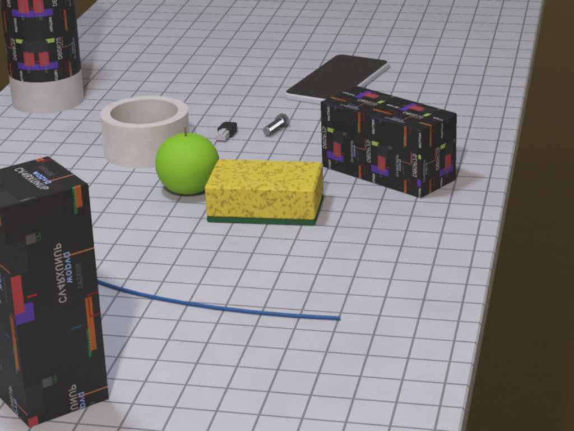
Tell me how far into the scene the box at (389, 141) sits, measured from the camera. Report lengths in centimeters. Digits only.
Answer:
158.4
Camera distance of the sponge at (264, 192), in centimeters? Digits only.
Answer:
152.2
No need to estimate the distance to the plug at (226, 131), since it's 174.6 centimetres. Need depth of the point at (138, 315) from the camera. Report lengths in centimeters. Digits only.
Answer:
137.3
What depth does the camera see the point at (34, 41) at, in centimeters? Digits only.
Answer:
180.1
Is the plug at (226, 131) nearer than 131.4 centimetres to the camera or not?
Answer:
no
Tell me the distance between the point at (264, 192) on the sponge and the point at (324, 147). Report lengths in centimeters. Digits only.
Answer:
15.4
